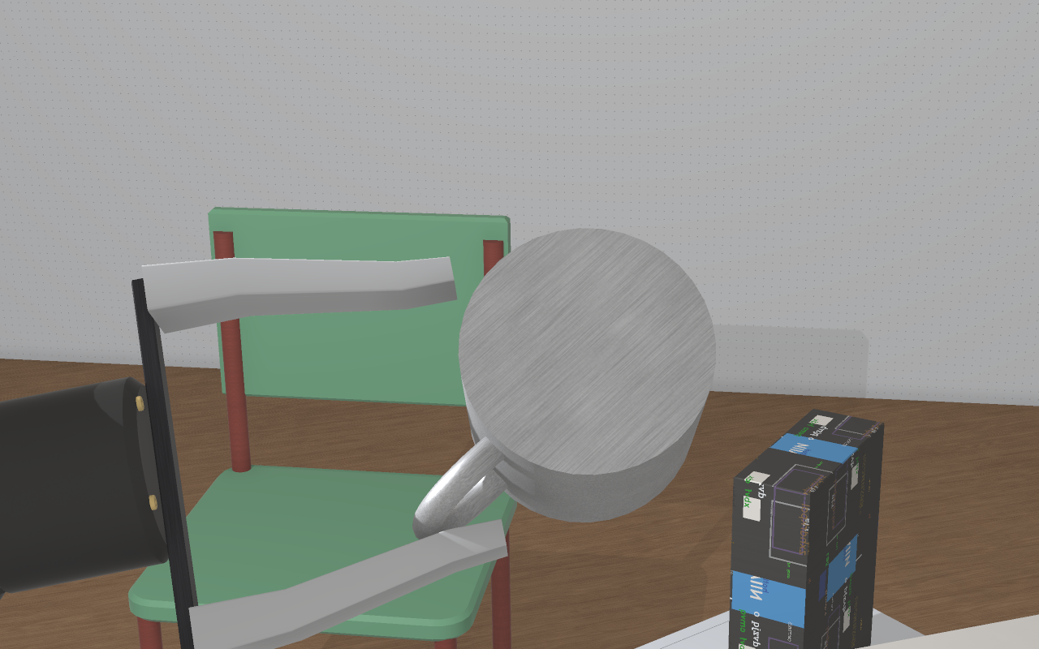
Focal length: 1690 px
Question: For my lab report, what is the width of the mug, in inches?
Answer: 3.1 in.

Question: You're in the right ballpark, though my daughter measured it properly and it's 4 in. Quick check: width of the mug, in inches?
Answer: 4 in.

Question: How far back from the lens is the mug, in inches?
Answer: 27.9 in.

